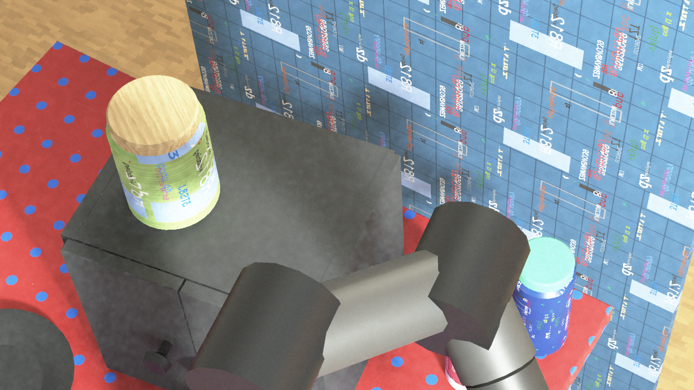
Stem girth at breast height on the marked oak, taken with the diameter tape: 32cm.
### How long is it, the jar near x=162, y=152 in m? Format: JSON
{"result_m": 0.14}

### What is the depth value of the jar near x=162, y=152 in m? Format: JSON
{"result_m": 1.23}

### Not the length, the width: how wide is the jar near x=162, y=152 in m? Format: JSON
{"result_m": 0.08}

